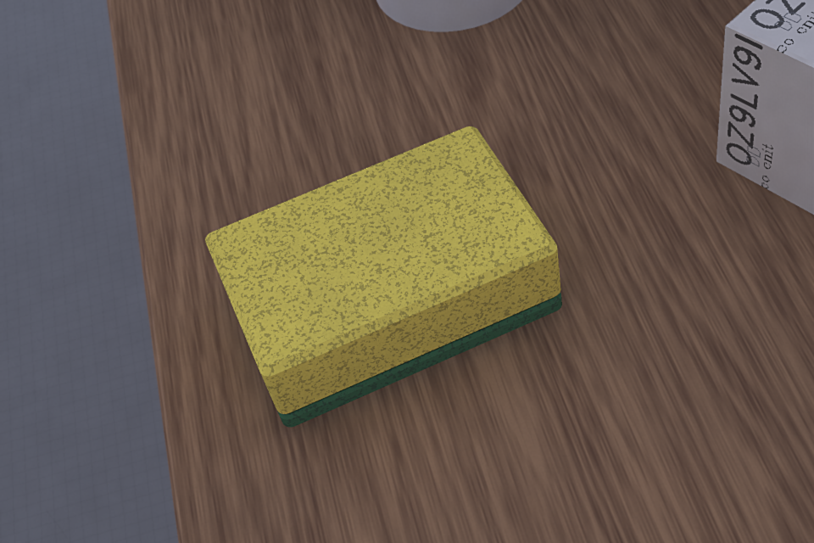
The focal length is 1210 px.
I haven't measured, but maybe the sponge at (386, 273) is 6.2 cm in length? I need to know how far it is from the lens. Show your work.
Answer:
Actual size ≈ 8.6 cm
Endpoints: (244, 333), (530, 207)
Apparent size = √((530 - 244)² + (333 - 207)²) = 313 px
Distance = focal length · actual size / apparent size = 1210 · 8.6 / 313 = 33.2 cm
